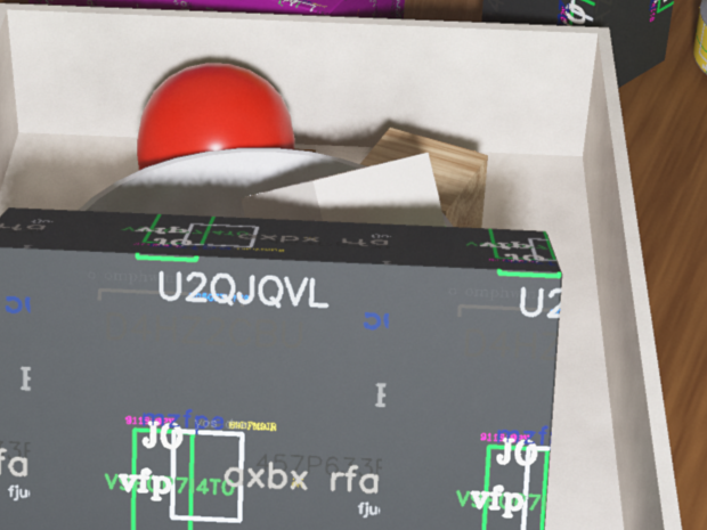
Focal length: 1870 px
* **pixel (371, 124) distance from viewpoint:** 37 inches
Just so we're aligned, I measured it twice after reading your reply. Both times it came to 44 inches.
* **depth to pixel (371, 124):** 44 inches
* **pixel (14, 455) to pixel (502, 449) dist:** 8 inches
